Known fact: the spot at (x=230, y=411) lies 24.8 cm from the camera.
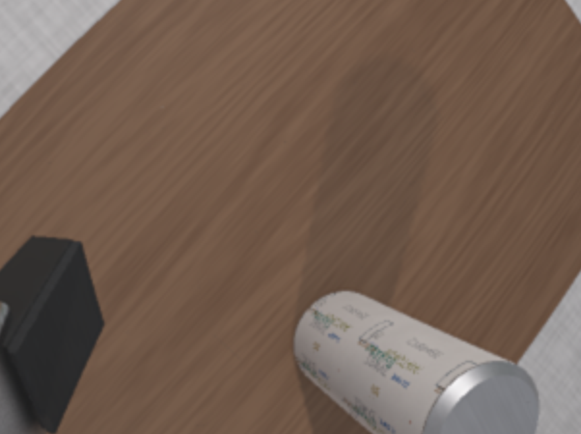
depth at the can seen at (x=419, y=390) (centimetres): 16.6
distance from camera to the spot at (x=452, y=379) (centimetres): 16
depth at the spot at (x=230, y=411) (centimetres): 24.8
